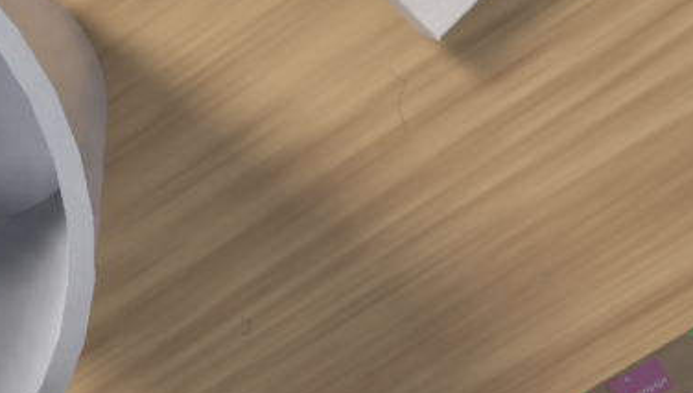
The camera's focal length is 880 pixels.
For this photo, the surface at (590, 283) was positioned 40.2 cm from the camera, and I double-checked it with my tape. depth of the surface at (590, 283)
40.2 cm
